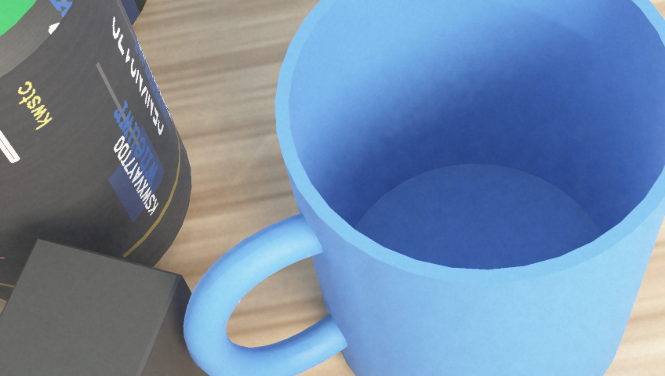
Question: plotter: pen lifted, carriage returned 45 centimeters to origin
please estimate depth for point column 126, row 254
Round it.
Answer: 32 centimeters

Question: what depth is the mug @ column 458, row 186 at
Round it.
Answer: 35 centimeters

